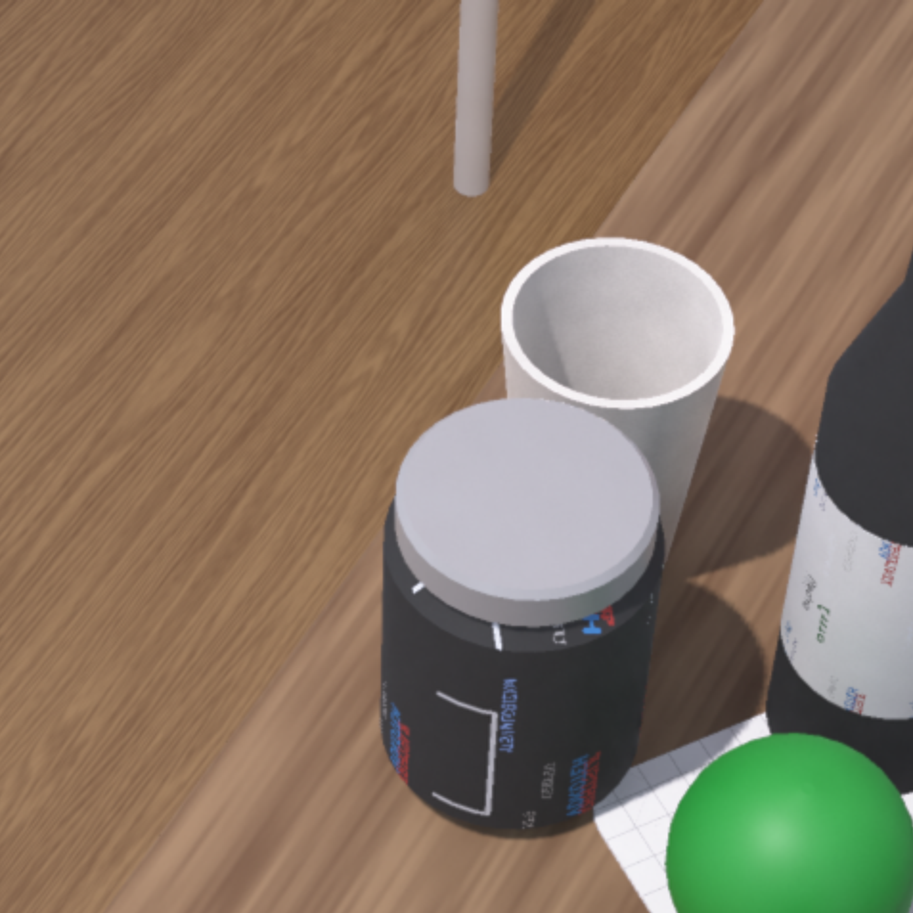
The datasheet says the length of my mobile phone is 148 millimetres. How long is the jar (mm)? Approximately 124 millimetres.
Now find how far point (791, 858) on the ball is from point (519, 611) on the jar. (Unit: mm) Approximately 96 millimetres.
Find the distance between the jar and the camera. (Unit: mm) Approximately 762 millimetres.
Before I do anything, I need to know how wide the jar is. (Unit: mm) Approximately 73 millimetres.
